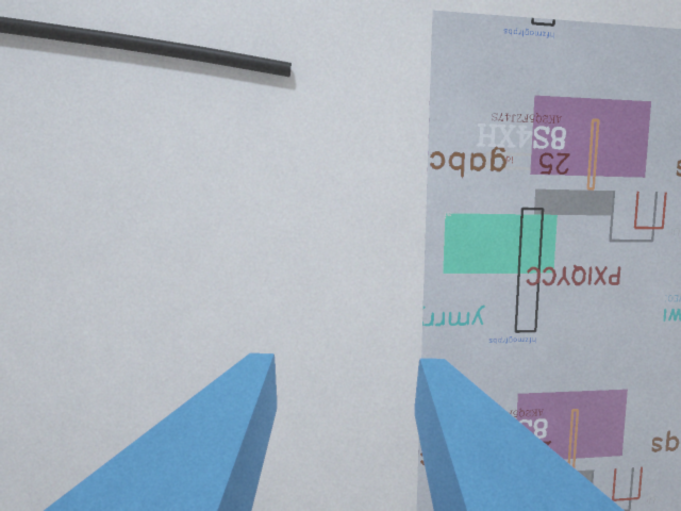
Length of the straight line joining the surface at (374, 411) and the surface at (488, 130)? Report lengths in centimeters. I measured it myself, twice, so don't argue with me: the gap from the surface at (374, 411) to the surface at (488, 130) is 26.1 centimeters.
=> You said it's 26.1 centimeters.
